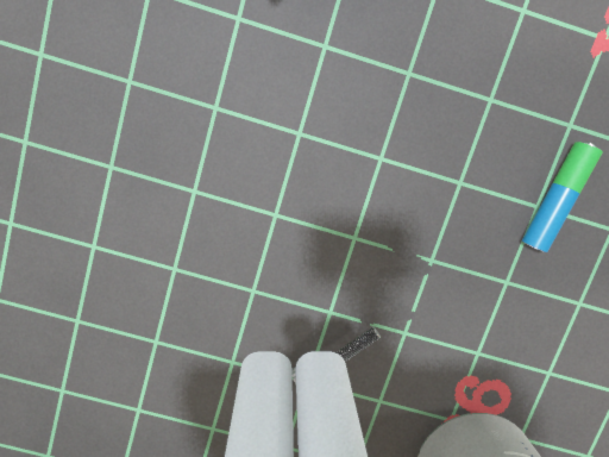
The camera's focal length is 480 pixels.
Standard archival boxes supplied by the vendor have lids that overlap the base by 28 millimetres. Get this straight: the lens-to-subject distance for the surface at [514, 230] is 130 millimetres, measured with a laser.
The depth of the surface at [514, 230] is 130 millimetres.
